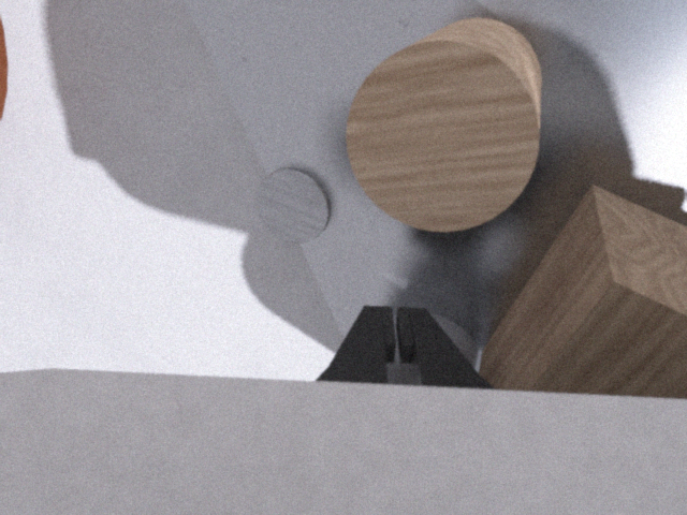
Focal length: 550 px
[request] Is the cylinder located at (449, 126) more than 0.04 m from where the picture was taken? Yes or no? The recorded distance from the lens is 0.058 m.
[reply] yes
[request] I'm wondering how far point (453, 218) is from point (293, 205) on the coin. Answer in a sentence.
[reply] I get 0.049 m.
